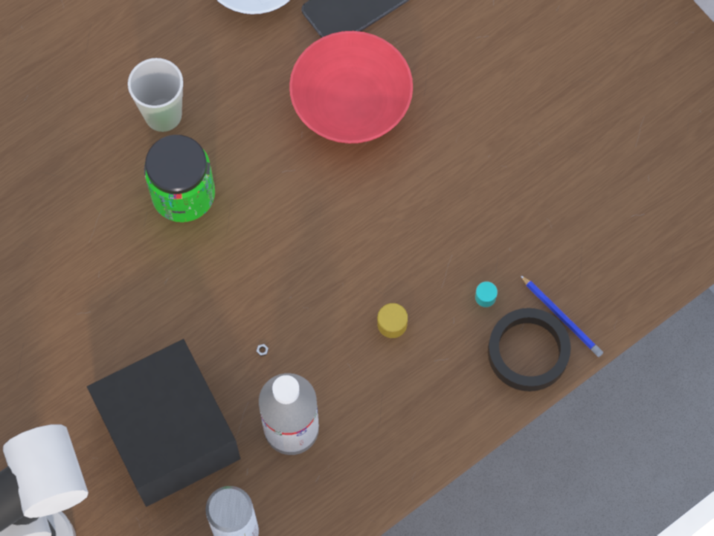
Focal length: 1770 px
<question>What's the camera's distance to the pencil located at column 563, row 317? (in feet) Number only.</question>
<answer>7.2</answer>
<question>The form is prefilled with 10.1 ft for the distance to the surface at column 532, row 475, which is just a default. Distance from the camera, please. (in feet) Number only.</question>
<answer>9.3</answer>
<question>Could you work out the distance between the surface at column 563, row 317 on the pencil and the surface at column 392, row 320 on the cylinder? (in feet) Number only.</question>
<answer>0.7</answer>
